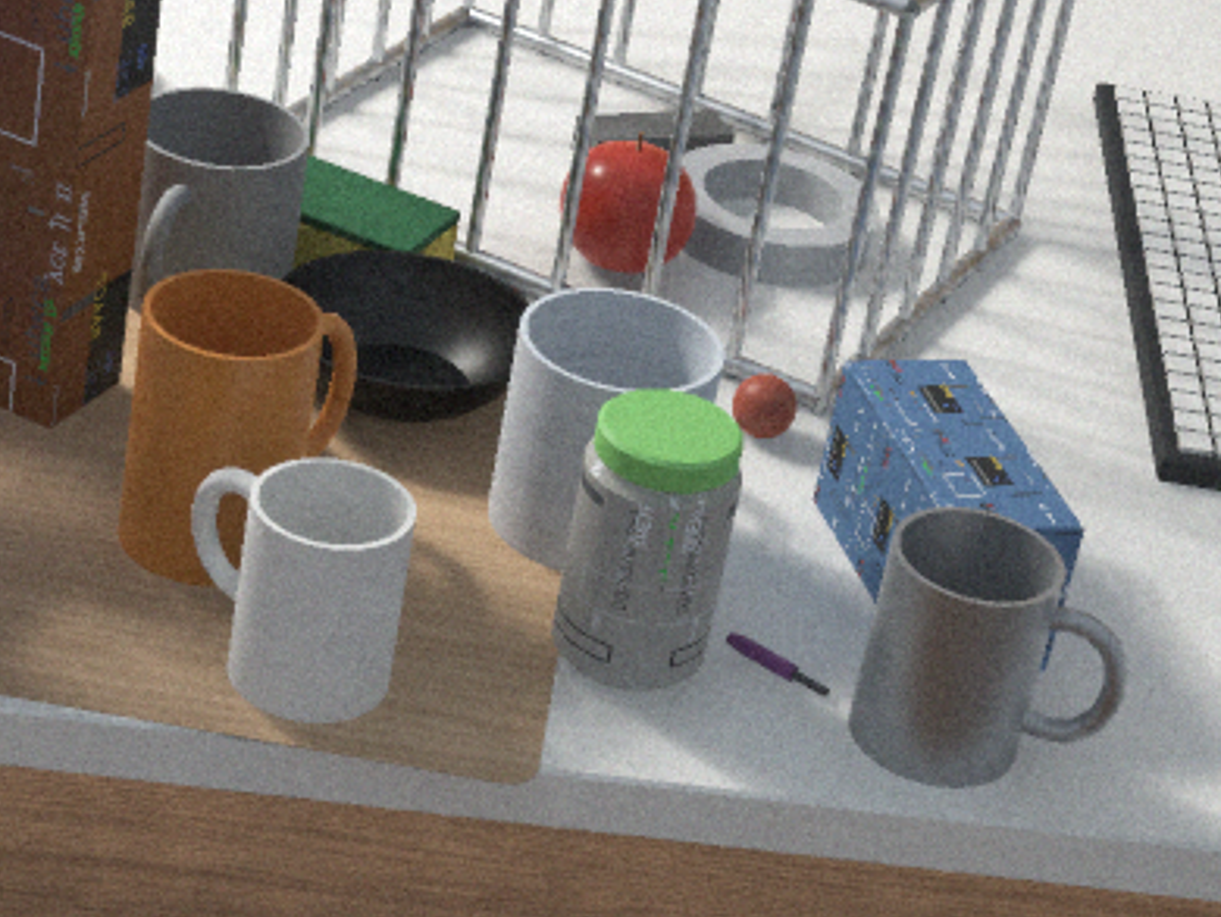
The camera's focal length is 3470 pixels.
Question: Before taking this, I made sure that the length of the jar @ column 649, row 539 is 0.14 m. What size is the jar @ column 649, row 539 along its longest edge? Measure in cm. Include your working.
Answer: True size ≈ 14.0 cm (from the question)
No estimate is needed, so the answer is 14.0 cm.
